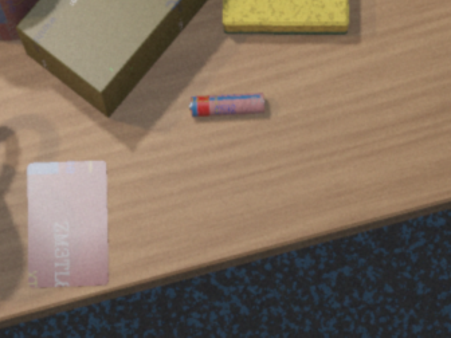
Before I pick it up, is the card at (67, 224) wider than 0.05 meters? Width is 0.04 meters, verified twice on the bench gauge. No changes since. no
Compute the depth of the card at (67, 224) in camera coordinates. approx. 1.04 meters
